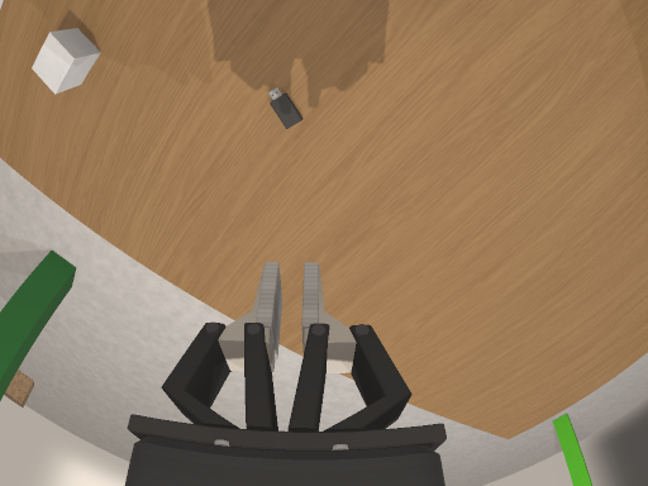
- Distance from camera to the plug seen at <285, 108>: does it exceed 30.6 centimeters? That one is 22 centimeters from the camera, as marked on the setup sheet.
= No.
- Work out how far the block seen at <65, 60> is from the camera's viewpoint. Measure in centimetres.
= 16.4
